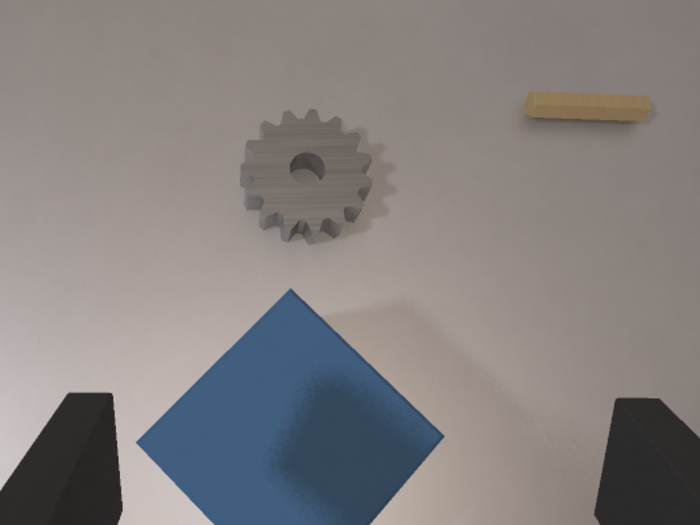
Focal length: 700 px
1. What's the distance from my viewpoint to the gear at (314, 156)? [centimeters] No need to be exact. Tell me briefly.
About 20 centimeters.
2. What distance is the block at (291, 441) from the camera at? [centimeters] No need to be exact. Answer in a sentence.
It's about 15 centimeters away.
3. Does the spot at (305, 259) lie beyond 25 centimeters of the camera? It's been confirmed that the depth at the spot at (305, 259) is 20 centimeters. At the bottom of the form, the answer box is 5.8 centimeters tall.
no
